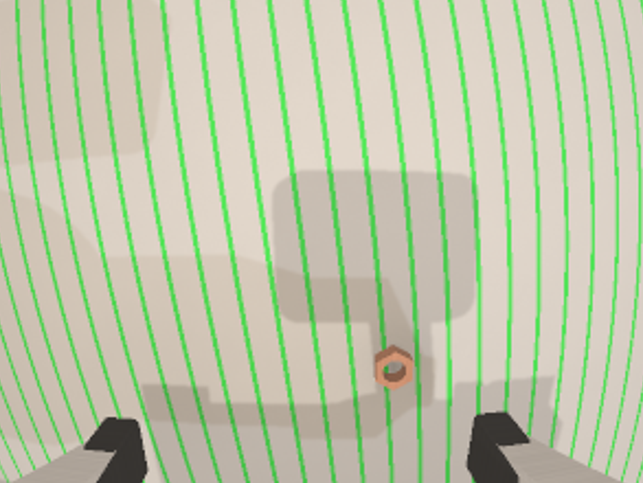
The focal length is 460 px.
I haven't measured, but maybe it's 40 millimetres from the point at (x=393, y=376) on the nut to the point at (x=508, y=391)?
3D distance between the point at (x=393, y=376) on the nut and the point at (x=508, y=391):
36 millimetres
